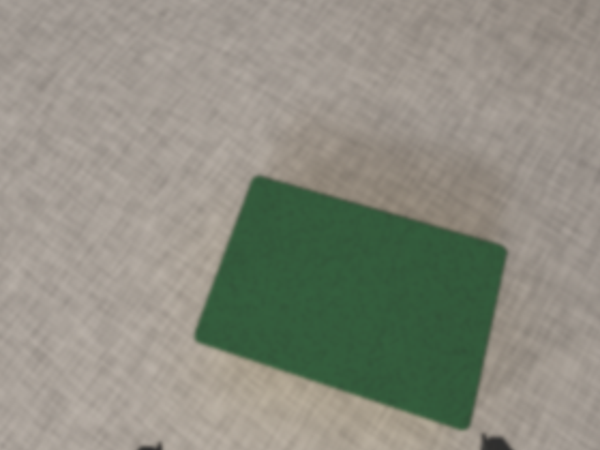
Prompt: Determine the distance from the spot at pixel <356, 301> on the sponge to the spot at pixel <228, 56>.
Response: My estimate is 14.5 cm.

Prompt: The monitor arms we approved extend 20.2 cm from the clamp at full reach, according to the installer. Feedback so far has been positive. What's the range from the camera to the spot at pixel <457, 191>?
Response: Around 28.4 cm.

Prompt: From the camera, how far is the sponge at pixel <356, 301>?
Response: I'd estimate 23.9 cm.

